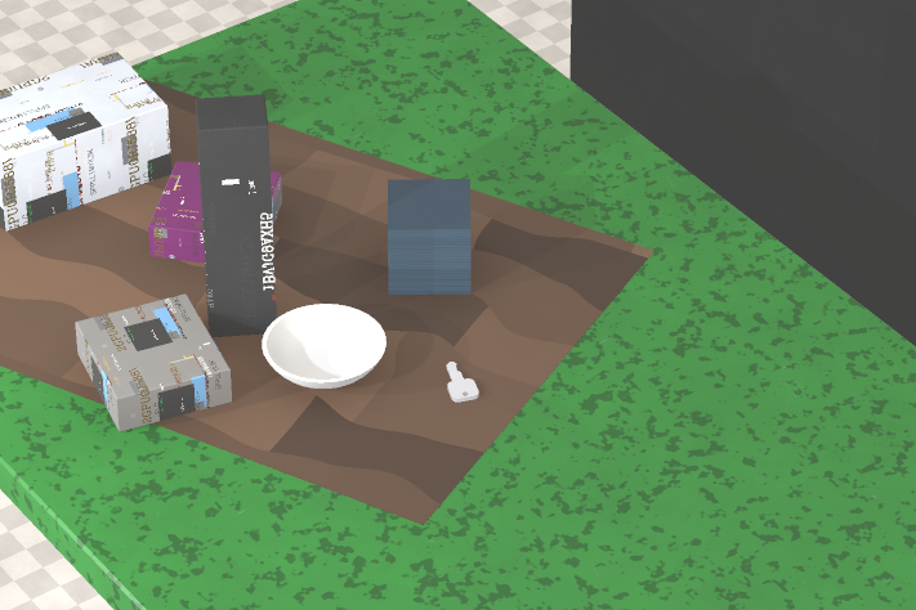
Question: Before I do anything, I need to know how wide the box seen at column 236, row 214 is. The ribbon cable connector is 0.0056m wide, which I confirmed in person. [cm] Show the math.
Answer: Distance from the camera ≈ 231.4 cm
Opposite edges: (203, 217), (271, 213)
Apparent span = √((271 - 203)² + (217 - 213)²) = 68 px
Focal length ≈ 3600 px
Actual span = distance from the camera · apparent span / focal length = 231.4 · 68 / 3600 = 4.4 cm
